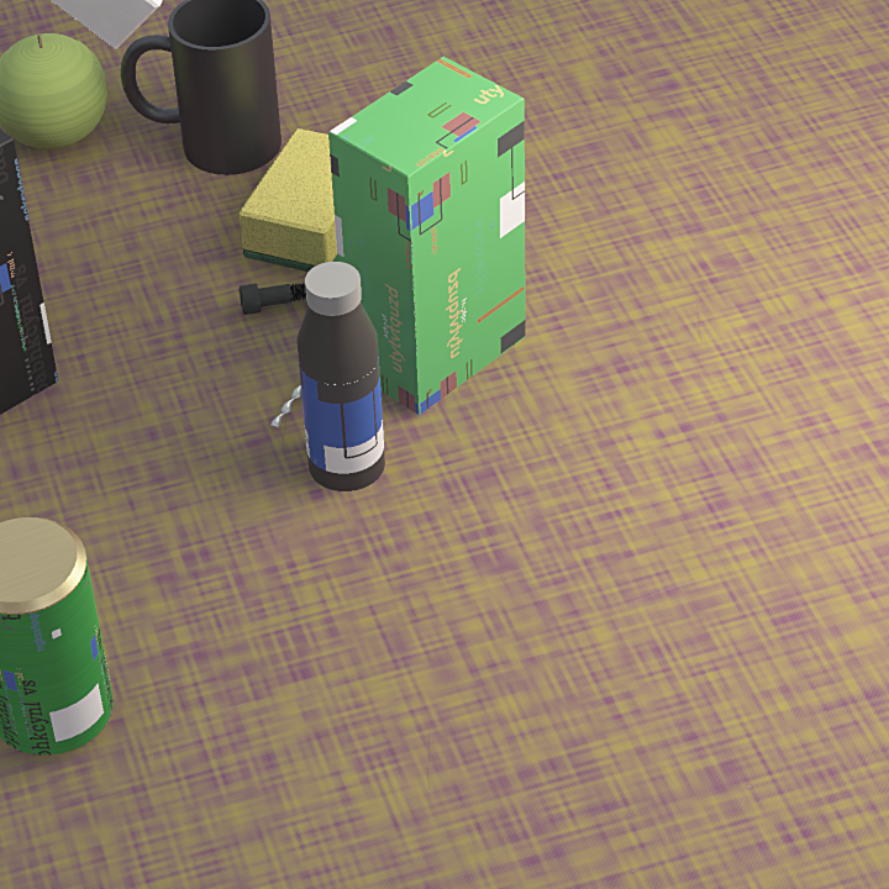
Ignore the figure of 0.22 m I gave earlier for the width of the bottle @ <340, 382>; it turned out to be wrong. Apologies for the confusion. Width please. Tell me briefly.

The bottle @ <340, 382> measures 0.04 m across.

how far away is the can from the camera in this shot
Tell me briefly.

The camera sees the can at a depth of 1.24 m.

